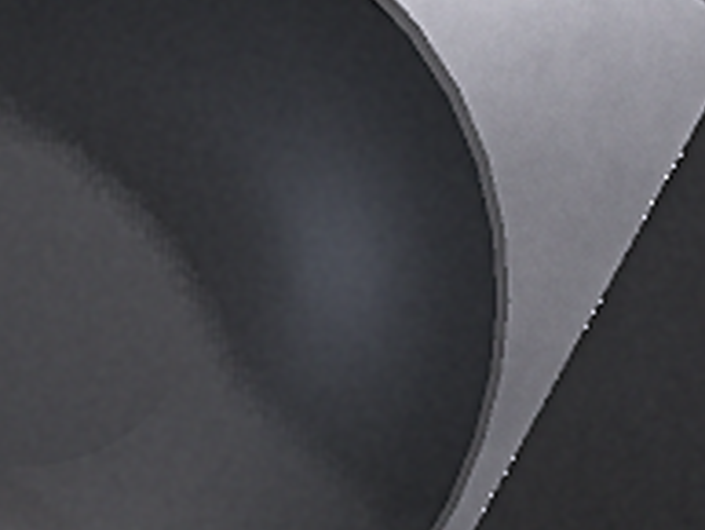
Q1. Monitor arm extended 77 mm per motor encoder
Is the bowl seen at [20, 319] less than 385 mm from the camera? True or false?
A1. true

